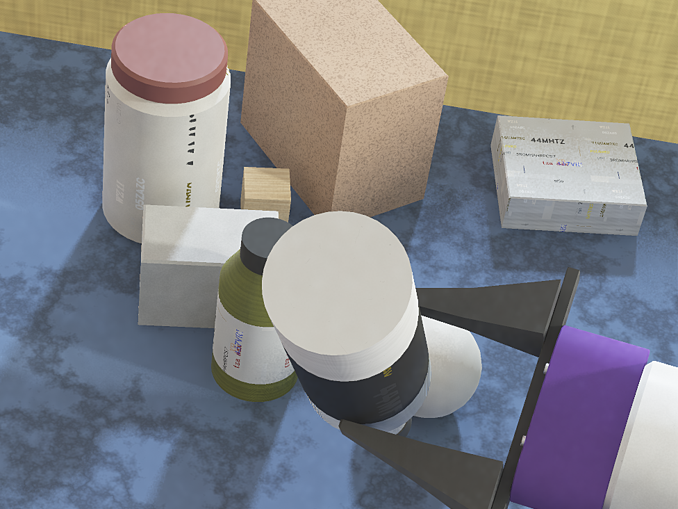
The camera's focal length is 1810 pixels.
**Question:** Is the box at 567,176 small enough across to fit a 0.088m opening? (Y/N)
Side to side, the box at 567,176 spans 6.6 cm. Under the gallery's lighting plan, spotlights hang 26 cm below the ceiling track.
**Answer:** Y

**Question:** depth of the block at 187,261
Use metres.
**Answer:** The depth is 0.732m.

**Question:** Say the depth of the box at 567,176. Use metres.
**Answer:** 0.815m from the camera.

